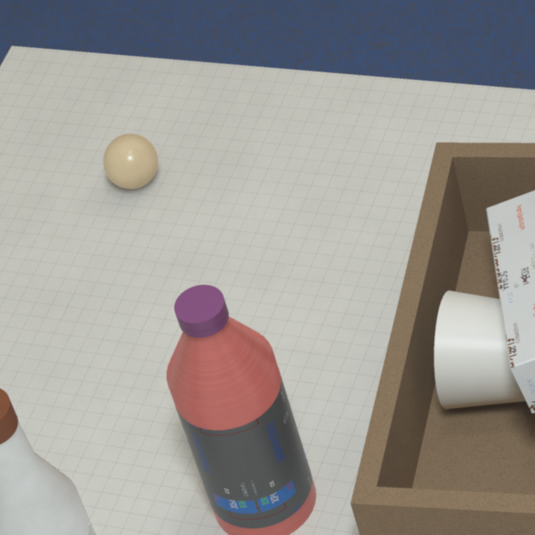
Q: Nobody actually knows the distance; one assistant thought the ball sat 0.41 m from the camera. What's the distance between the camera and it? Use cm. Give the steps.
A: Physical size ≈ 3.9 cm
Endpoints: (103, 161), (157, 161)
Apparent size = 157 − 103 = 54 px
Focal length ≈ 2540 px
Distance from the camera = focal length × physical size / apparent size = 2540 × 3.9 / 54 = 183.4 cm
